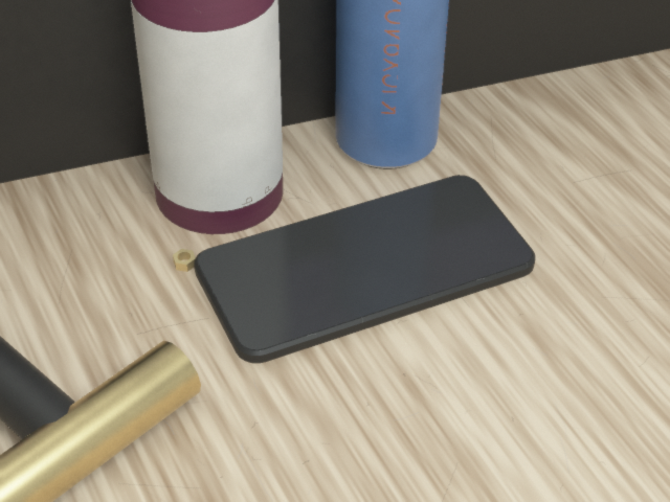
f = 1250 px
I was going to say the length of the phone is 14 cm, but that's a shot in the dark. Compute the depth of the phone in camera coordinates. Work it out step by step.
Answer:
Actual span ≈ 14.8 cm
Edge pixels: (215, 312), (506, 217)
Span in pixels = √((506 - 215)² + (312 - 217)²) = 306 px
Depth = focal length × actual span / span in pixels = 1250 × 14.8 / 306 = 60.5 cm
